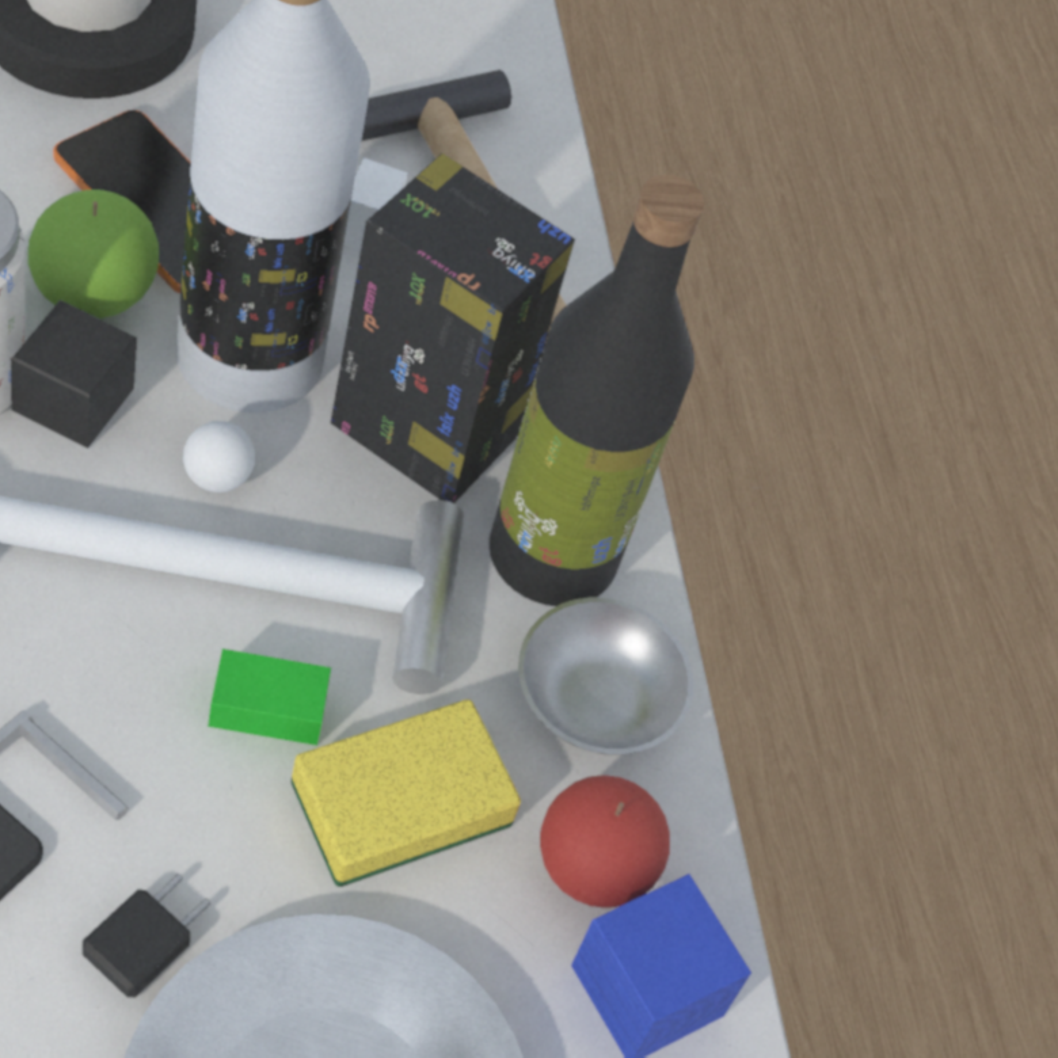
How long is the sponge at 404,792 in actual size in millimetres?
The true length of the sponge at 404,792, not its pixel size, is 105 mm.
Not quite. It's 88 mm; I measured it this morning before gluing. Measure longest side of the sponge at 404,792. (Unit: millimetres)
Along its longest axis, the sponge at 404,792 measures 88 mm.
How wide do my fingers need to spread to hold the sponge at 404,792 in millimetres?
The sponge at 404,792 measures 59 mm across.
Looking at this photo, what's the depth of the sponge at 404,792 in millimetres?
The z-distance from the camera to the sponge at 404,792 is 958 mm.
